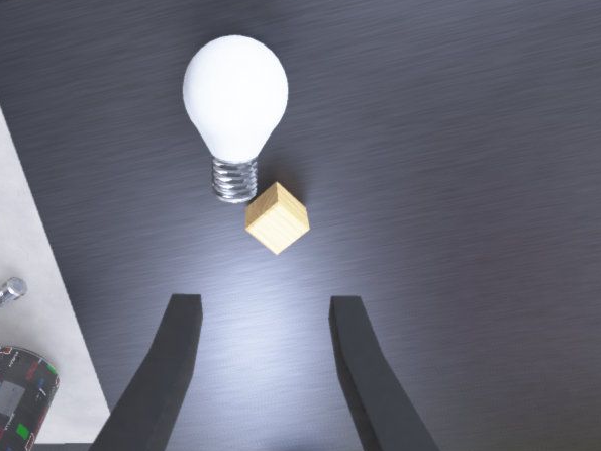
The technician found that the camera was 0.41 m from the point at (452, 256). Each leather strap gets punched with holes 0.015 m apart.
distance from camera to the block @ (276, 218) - 0.33 m.
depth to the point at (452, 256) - 0.41 m.
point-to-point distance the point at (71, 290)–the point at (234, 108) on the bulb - 0.27 m.
